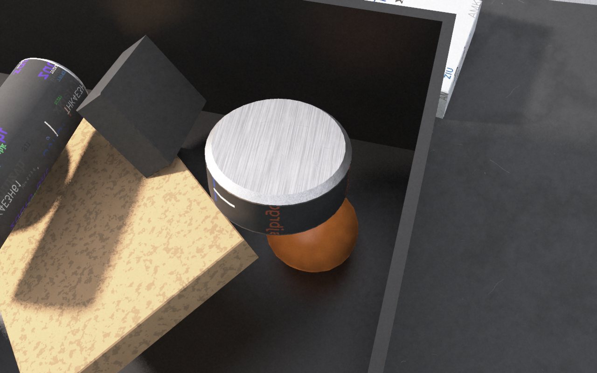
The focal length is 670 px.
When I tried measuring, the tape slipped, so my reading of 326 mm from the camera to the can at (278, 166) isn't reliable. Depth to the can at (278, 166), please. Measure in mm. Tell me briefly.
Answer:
About 371 mm from the camera.
